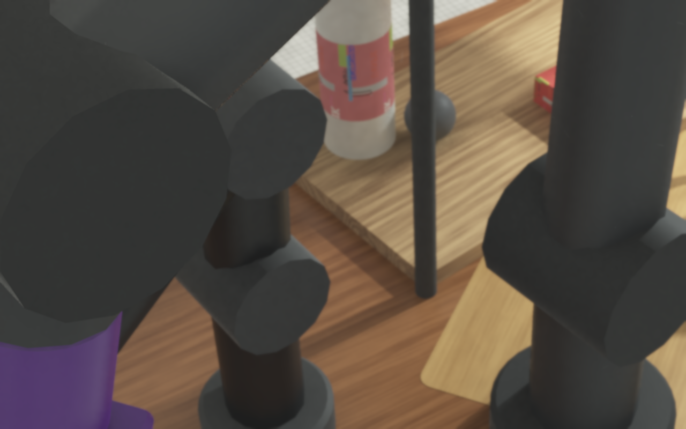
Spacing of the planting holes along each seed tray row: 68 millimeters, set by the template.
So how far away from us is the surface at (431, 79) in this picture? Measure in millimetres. 954 millimeters
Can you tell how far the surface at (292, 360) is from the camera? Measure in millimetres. 937 millimeters
